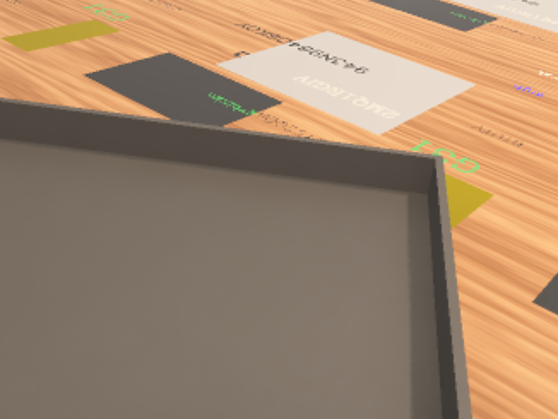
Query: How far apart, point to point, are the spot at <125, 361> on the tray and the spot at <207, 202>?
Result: approximately 74 millimetres
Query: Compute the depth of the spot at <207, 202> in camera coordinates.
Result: approximately 223 millimetres
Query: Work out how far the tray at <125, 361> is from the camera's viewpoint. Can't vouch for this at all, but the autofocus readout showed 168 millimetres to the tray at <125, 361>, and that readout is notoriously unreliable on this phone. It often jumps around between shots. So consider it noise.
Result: approximately 162 millimetres
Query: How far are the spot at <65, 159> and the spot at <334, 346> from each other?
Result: approximately 126 millimetres
